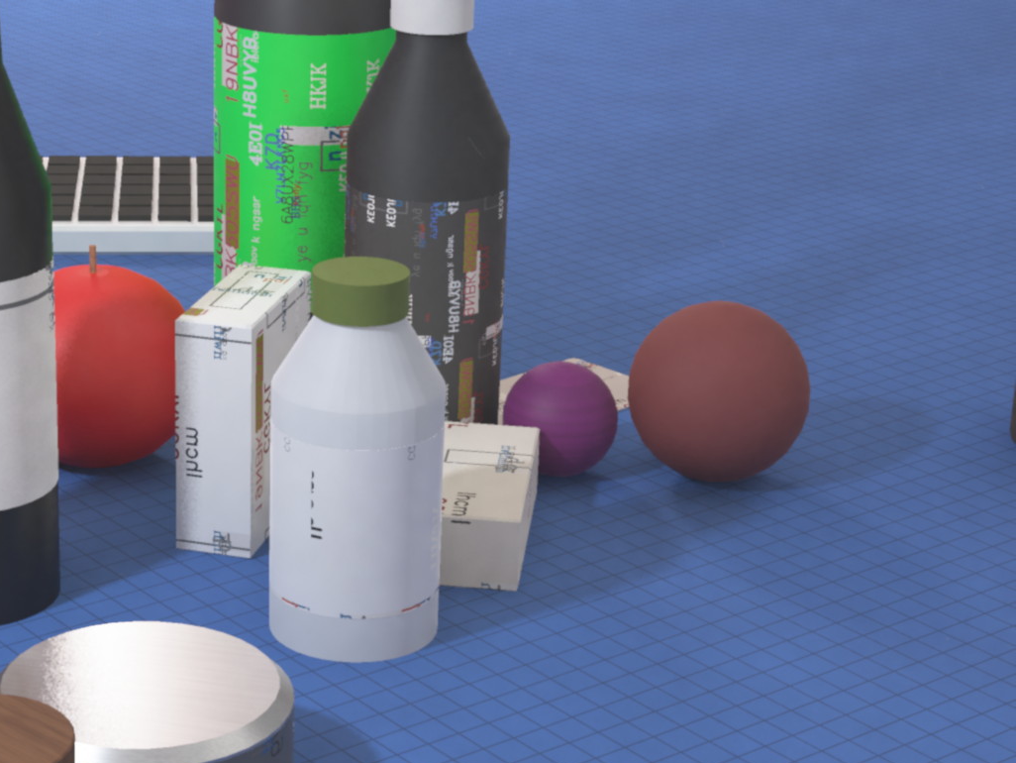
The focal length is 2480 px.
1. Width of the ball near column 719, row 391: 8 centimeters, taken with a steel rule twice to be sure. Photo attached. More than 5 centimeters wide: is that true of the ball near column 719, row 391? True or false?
true
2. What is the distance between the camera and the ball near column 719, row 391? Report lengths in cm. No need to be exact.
109
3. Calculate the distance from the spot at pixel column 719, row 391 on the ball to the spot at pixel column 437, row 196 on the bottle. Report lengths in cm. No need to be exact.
15
